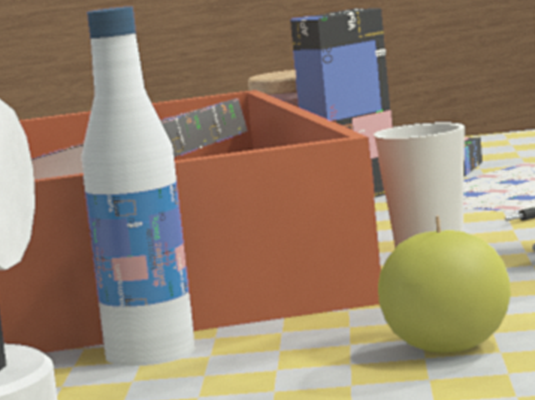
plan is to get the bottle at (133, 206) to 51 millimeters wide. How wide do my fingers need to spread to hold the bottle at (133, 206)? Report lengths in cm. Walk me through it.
Depth: about 104.9 cm
Edges: (85, 192), (176, 181)
Size in the image = sqrt((176 - 85)^2 + (192 - 181)^2) = 92 px
Focal length: about 1610 px
True size = depth * size in the image / focal length = 104.9 * 92 / 1610 = 6.0 cm
